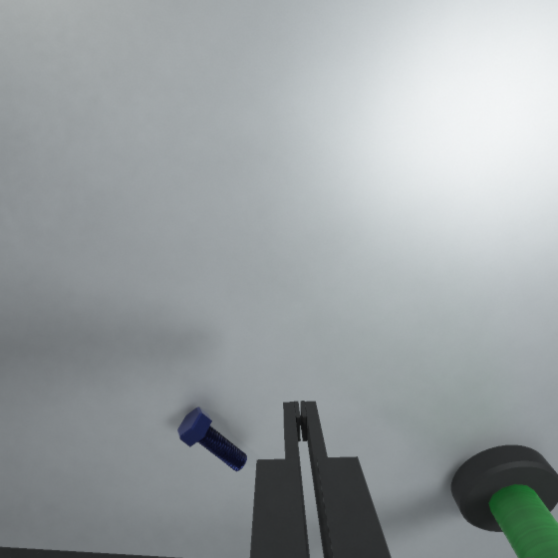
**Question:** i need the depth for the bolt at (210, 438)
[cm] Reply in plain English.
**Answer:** I'd say 28.7 cm.

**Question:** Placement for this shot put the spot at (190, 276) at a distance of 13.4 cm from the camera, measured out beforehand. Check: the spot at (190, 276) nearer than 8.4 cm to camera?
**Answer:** No

